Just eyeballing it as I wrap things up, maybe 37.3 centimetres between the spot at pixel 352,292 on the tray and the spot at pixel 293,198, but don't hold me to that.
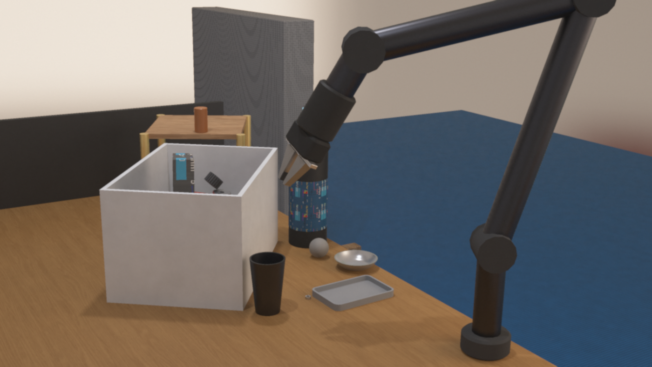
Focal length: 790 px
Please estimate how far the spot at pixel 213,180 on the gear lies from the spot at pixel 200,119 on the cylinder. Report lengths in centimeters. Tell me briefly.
The distance is about 20.8 centimetres.
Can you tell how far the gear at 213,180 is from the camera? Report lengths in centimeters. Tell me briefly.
It's roughly 168 centimetres from the lens.
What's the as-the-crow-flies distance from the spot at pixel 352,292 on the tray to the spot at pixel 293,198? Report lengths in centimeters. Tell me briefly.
Estimated: 31.1 centimetres.
